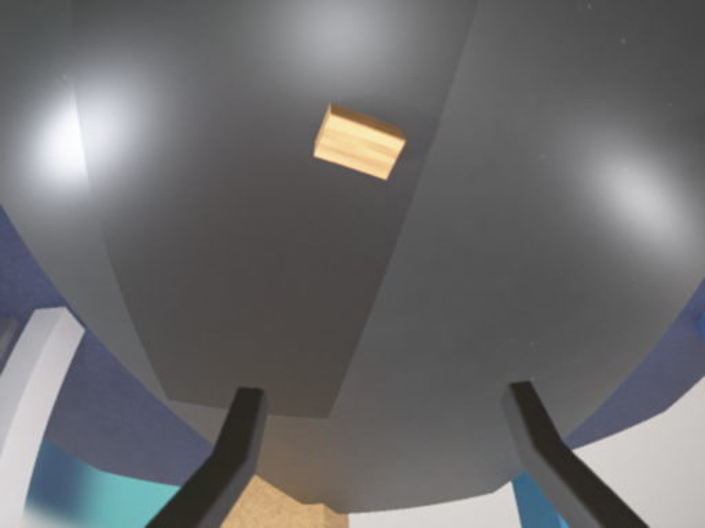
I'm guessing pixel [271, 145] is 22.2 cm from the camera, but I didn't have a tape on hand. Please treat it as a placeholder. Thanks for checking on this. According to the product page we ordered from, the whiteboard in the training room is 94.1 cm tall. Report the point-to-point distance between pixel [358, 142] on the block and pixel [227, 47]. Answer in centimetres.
7.9 cm
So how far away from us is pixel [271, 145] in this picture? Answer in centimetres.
17 cm
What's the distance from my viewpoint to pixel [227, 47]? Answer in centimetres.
13.3 cm
